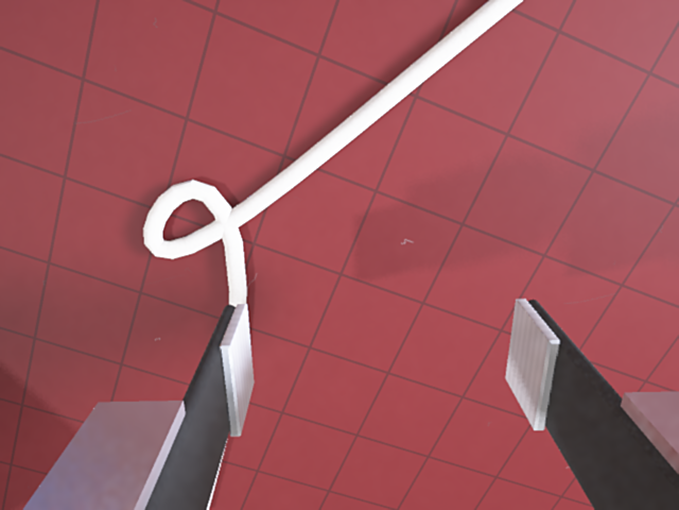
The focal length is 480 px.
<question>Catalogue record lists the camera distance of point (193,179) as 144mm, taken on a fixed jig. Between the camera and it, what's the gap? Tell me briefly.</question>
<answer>From what you told me, 144mm.</answer>
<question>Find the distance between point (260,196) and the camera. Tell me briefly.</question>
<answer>Depth: 141mm.</answer>
